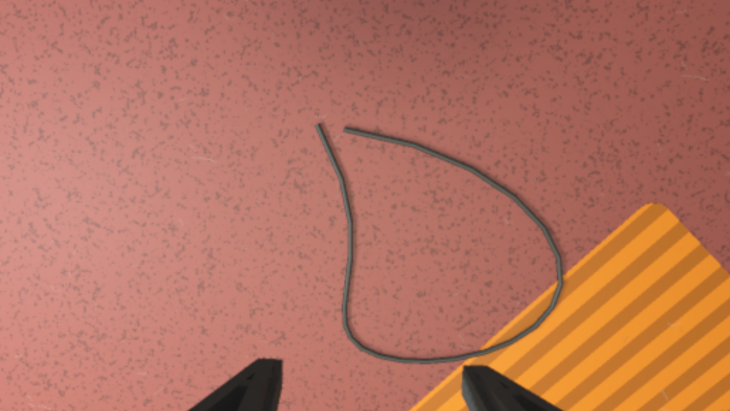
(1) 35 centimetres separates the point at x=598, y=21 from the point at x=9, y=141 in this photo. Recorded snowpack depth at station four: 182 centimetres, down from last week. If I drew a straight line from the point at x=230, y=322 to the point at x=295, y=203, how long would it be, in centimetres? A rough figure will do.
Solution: 9
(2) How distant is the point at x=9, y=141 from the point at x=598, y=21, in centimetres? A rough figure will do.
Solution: 35
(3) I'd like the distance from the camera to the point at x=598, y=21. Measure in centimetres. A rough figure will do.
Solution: 35
